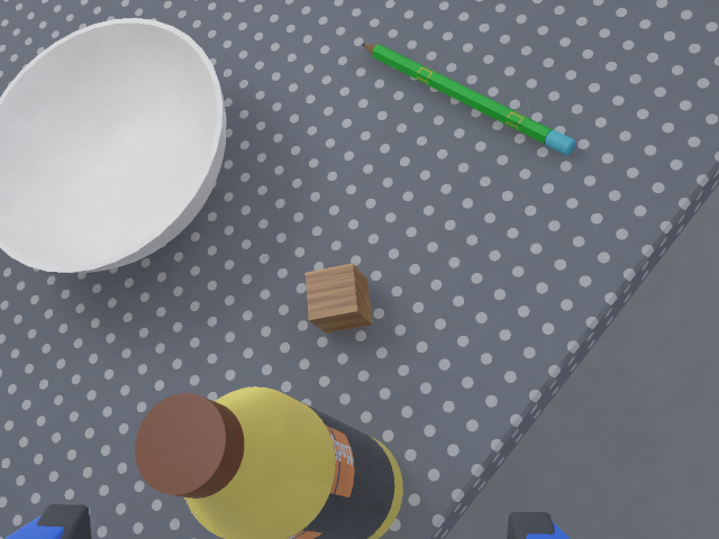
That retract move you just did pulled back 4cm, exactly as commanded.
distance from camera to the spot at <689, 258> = 113cm
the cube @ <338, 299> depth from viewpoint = 40cm
